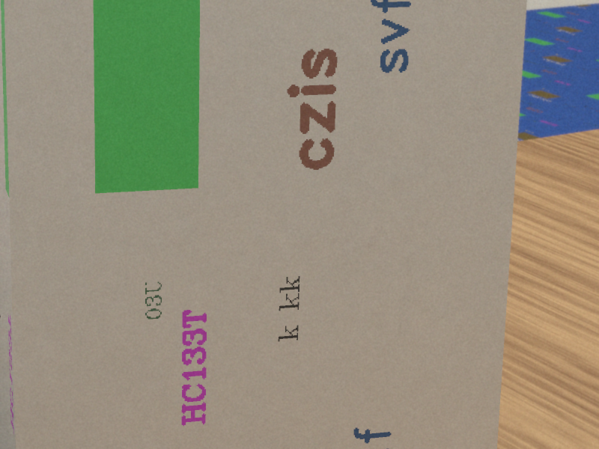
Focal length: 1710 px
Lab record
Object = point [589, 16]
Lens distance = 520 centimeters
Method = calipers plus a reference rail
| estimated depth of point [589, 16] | 520 centimeters |
